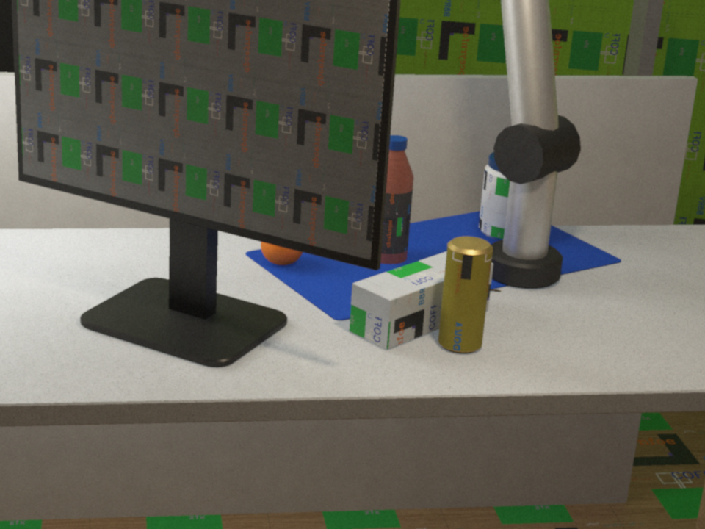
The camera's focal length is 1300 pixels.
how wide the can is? Maybe 0.05 m.
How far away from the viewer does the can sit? Depth: 1.53 m.
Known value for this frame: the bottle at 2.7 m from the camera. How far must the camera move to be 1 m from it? That comes to 1.7 m.
